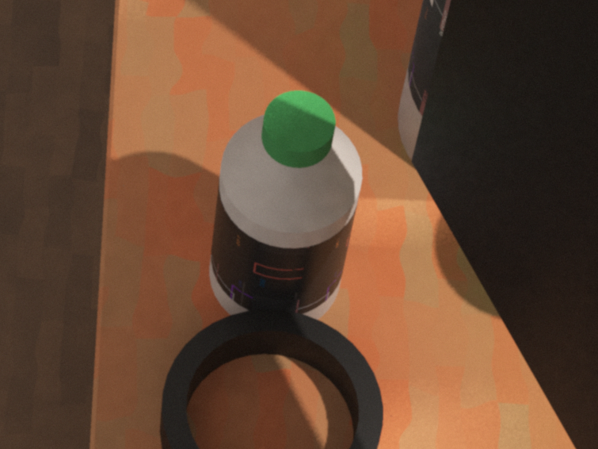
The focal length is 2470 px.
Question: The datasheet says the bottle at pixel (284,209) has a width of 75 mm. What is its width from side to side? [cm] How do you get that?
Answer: Real size = 7.5 cm (given)
Answer: 7.5 cm
